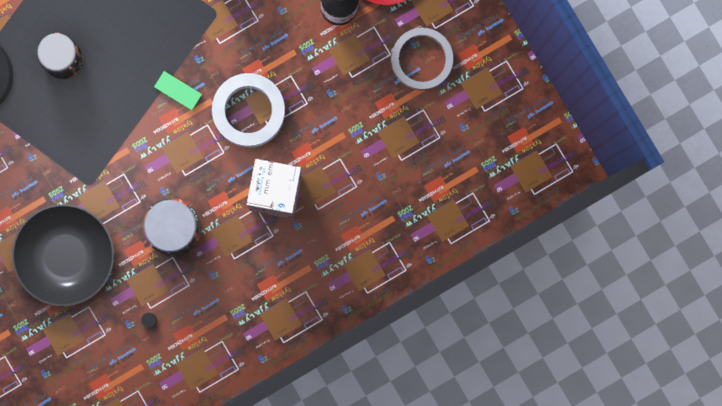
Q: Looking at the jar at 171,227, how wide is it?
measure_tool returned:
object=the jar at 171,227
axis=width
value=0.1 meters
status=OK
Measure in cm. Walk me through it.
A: Physical span: about 10.0 cm, as given
So the width is 10.0 cm.
